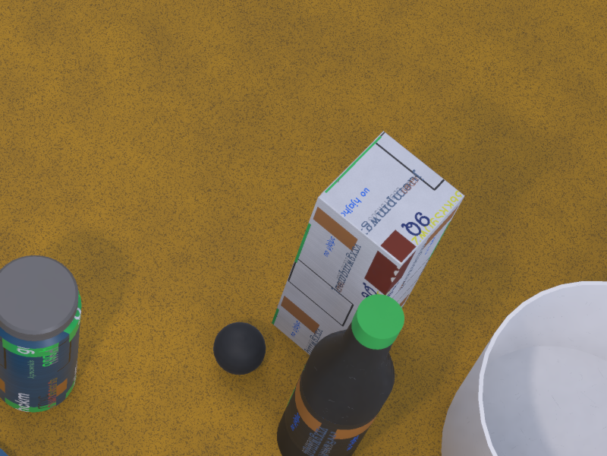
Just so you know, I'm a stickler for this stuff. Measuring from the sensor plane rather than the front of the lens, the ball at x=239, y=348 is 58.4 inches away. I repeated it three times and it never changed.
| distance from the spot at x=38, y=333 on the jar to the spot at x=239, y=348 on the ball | 10.1 inches |
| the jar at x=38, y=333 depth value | 50.9 inches |
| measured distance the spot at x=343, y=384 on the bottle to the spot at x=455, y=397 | 10.4 inches |
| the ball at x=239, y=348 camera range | 58.4 inches |
